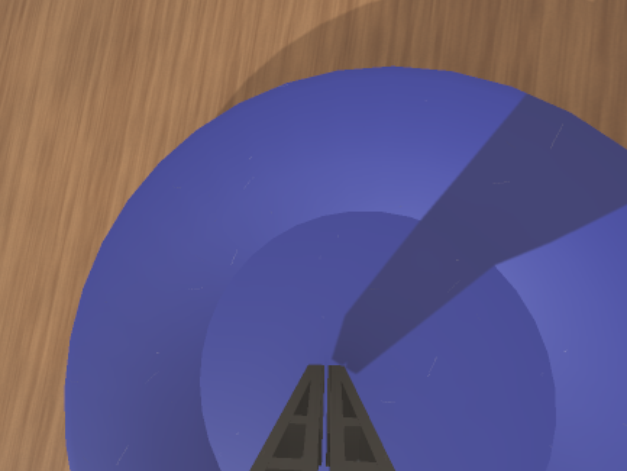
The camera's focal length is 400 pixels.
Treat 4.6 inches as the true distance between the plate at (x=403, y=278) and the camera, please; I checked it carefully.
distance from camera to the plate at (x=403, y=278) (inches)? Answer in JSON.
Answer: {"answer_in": 4.6}
